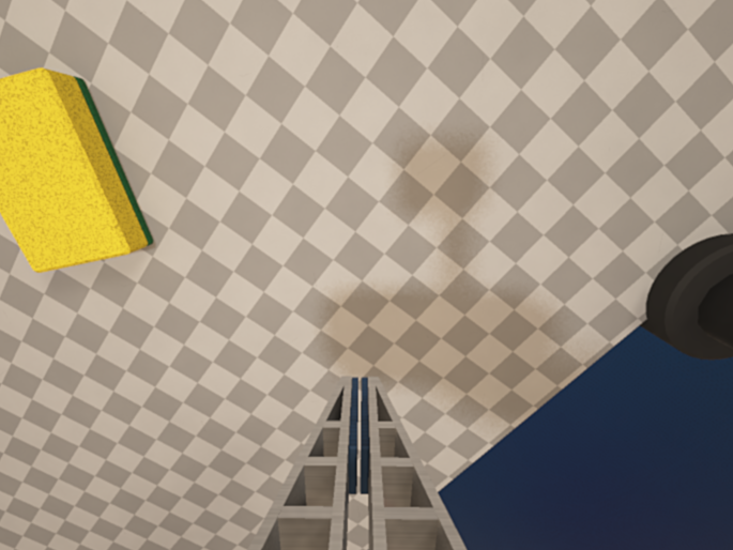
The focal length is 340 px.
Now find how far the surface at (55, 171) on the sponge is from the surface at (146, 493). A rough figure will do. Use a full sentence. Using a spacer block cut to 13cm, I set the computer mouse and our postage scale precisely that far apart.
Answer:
The surface at (55, 171) on the sponge and the surface at (146, 493) are 30cm apart.
